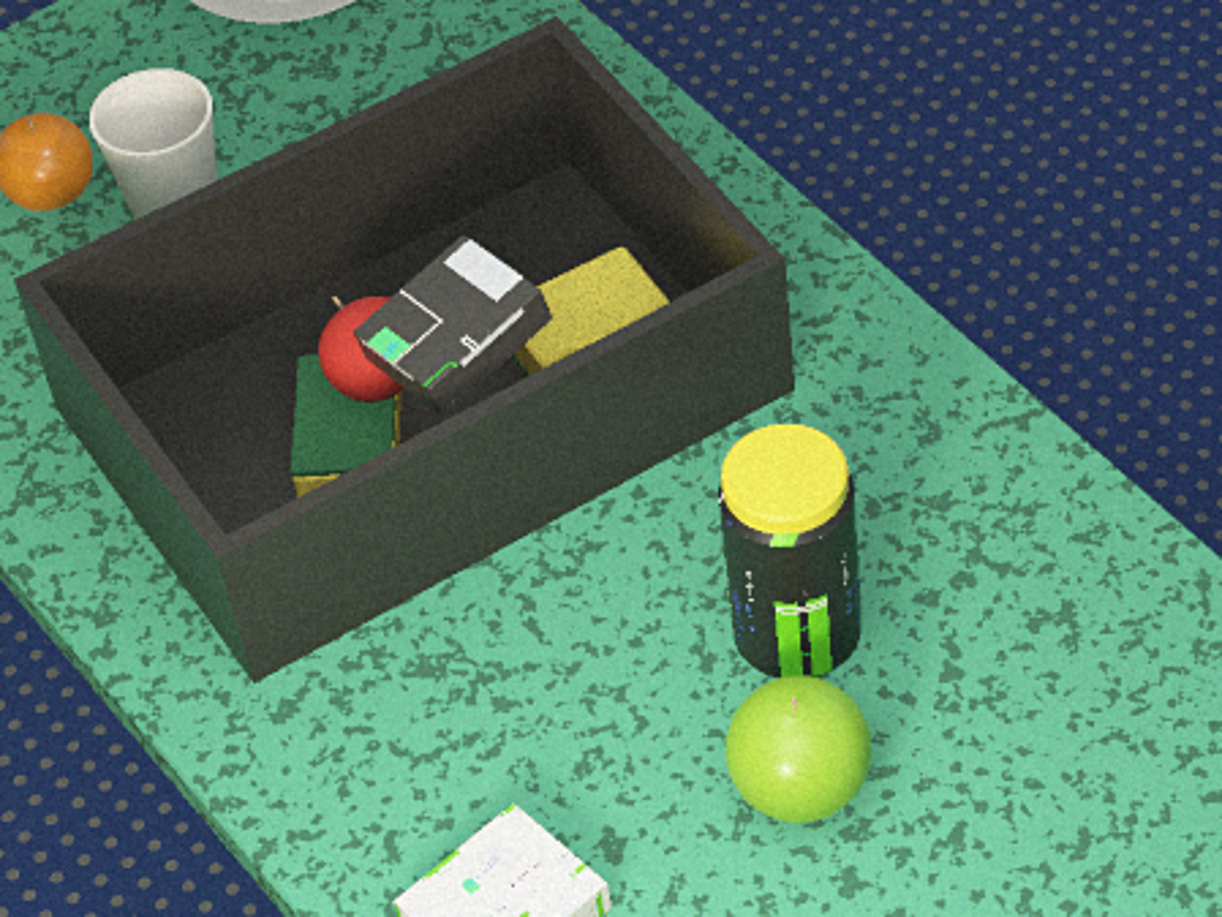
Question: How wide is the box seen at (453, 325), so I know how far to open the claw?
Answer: 0.1 m

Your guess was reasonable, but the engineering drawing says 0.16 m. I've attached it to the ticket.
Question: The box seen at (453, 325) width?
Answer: 0.16 m

